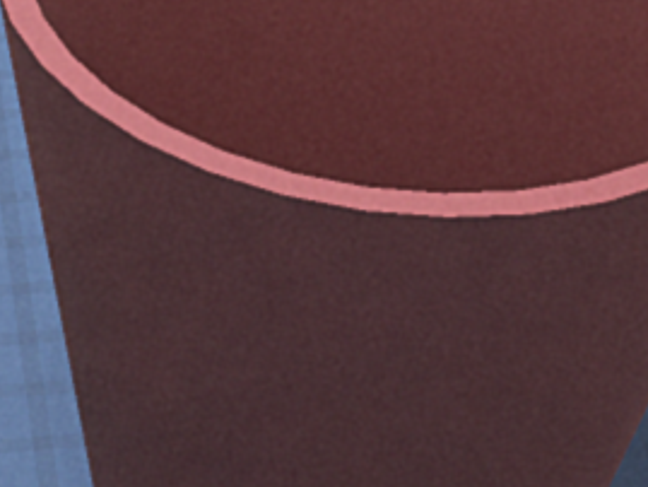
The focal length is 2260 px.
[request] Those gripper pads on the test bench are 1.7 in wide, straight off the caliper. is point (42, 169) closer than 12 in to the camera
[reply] yep
